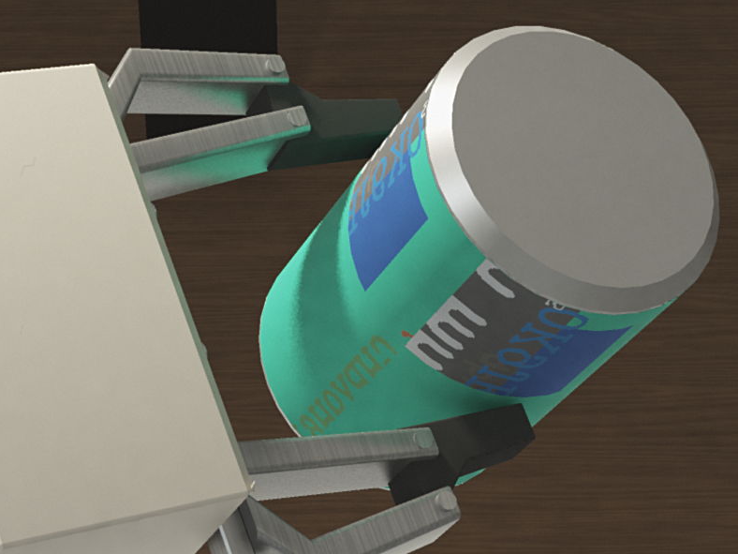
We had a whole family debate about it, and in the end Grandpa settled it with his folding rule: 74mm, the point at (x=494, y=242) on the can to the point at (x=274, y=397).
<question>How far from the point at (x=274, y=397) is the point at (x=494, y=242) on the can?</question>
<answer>74mm</answer>
